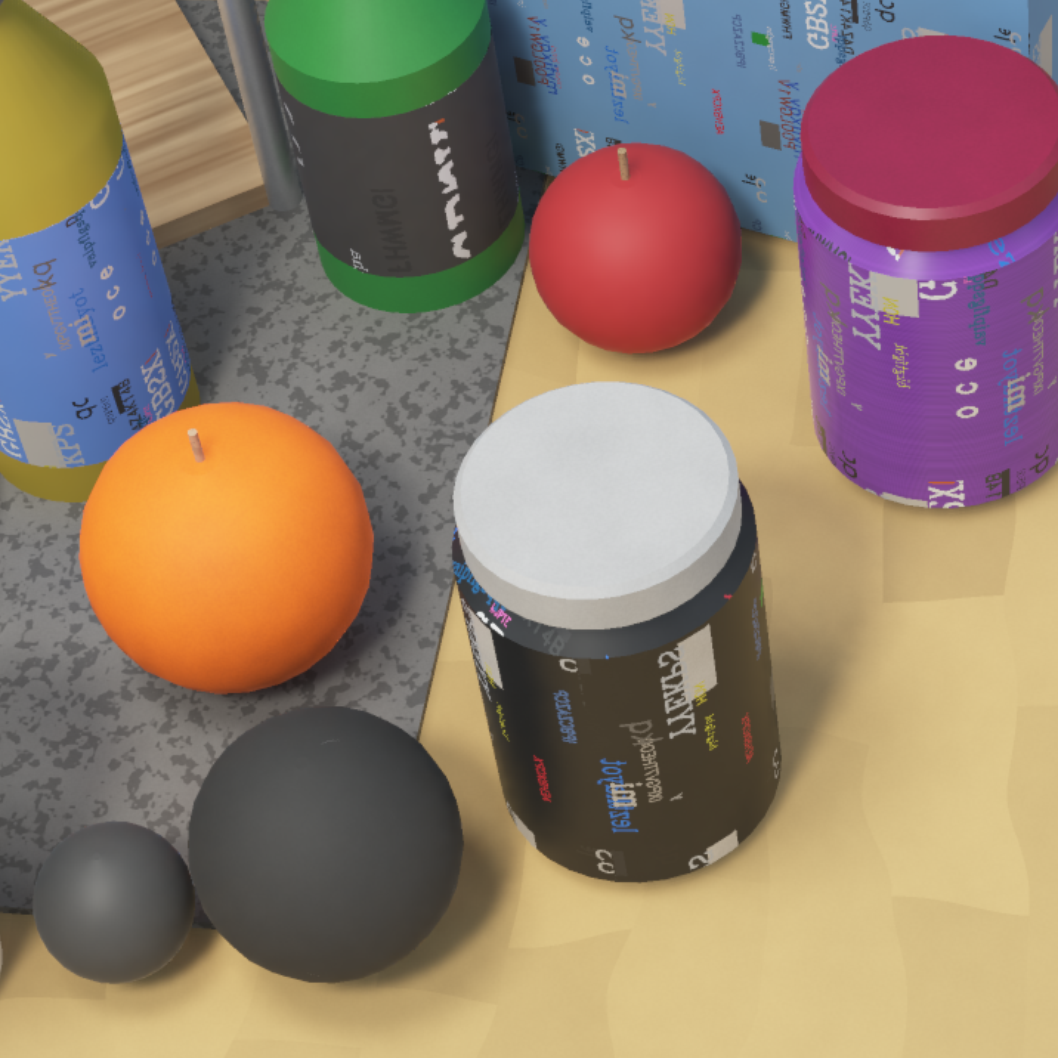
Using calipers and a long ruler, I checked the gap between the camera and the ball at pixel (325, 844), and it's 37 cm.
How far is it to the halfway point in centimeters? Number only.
18.5
